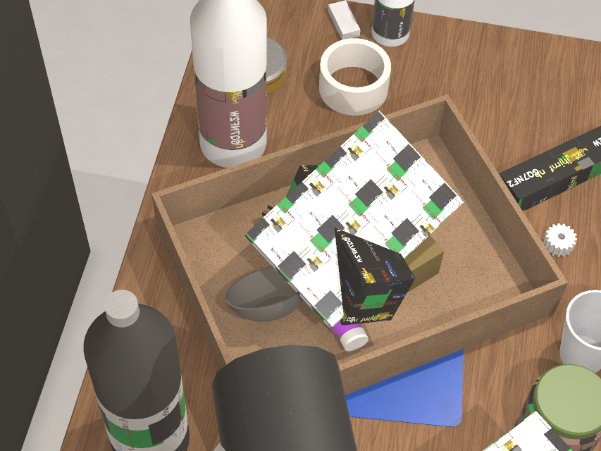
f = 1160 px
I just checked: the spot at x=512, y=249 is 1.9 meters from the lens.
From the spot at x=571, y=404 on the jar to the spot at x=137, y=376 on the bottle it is 0.59 meters.
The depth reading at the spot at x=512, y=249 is 1.9 meters.
